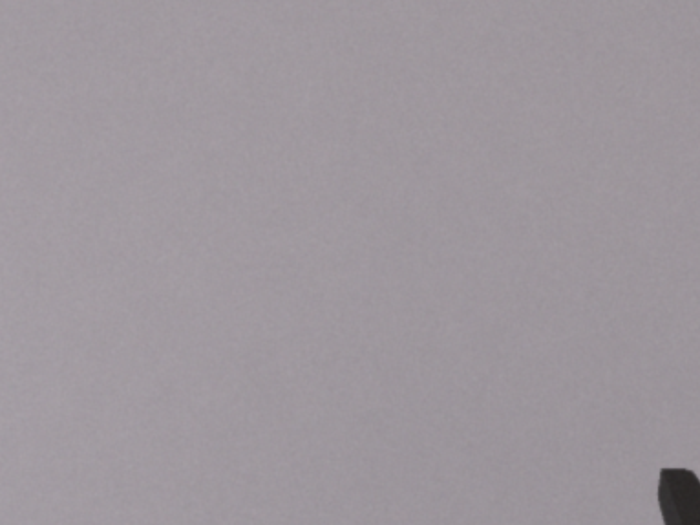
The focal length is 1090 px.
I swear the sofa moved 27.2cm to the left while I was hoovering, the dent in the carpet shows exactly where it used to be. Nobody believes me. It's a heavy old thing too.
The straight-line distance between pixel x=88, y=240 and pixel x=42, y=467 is 4.5cm.
